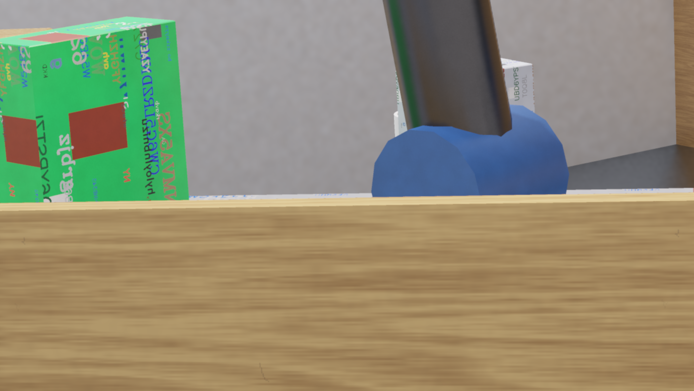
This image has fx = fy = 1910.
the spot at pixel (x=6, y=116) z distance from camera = 150.5 cm
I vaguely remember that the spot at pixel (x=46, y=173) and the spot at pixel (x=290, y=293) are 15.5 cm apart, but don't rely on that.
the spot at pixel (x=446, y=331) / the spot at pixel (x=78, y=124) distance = 49.9 cm
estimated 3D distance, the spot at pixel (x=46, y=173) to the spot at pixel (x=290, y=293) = 42.8 cm
